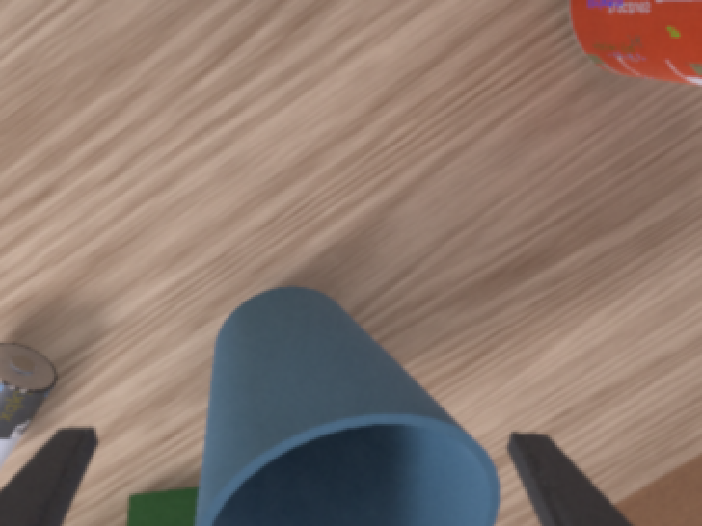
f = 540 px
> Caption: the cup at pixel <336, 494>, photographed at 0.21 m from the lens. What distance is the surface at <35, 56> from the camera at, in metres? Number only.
0.169
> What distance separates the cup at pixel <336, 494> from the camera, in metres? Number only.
0.21
